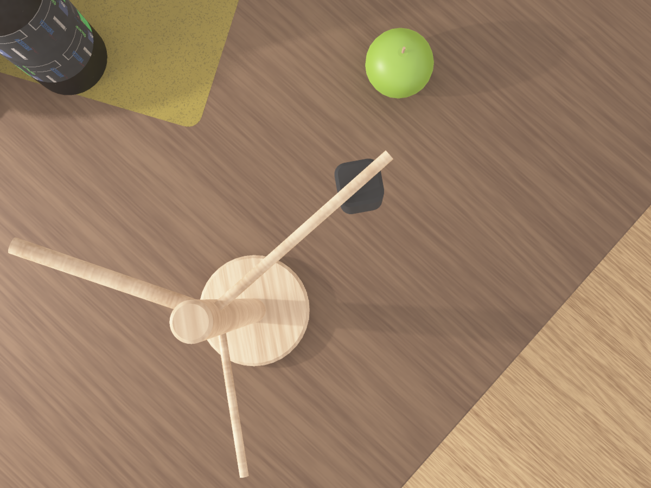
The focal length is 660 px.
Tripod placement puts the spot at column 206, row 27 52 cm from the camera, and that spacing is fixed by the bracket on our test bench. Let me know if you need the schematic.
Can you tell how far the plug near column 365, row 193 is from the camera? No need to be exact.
The distance between the lens and the plug near column 365, row 193 is 28 cm.

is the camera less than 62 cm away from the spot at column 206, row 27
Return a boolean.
True

